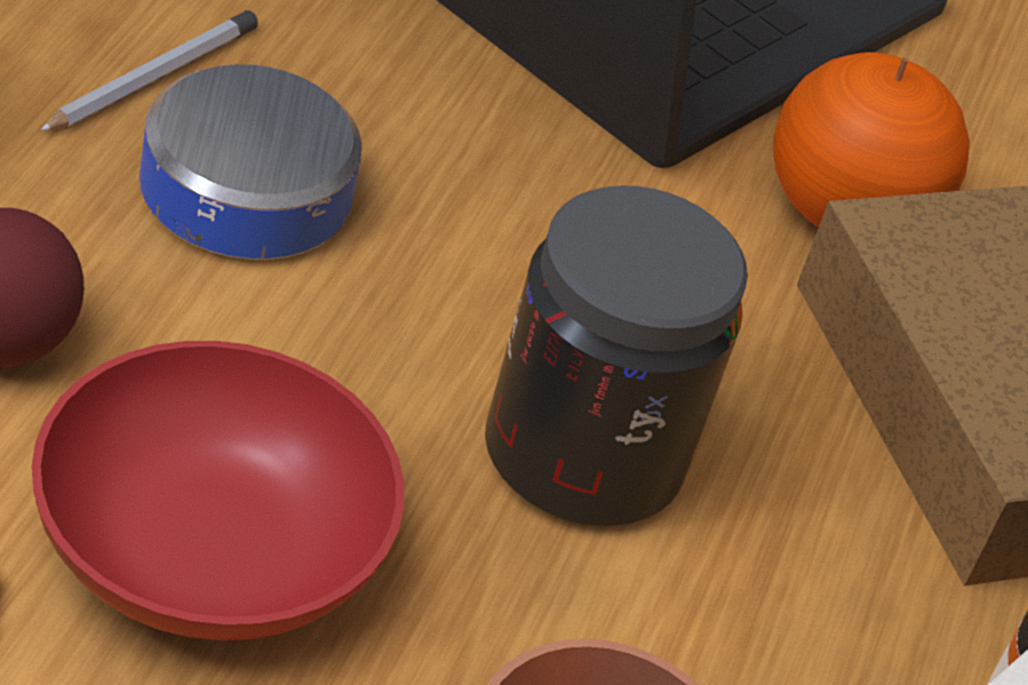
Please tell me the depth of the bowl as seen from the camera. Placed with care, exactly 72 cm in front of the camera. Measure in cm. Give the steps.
Depth = 72.0 cm (your figure)
No estimate is needed, so the answer is 72.0 cm.
